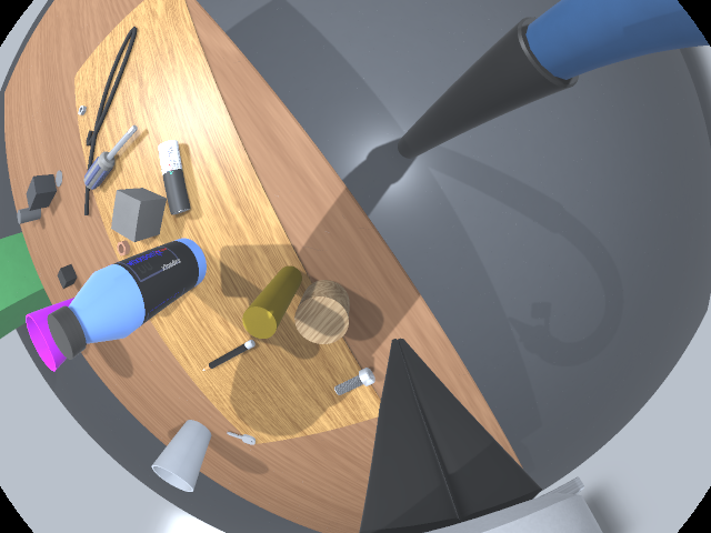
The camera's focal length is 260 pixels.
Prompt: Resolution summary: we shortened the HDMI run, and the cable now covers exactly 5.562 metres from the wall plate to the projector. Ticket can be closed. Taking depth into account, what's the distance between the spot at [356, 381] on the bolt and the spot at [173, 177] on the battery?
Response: 0.269 metres.

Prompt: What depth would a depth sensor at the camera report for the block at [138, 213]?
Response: 0.174 metres.

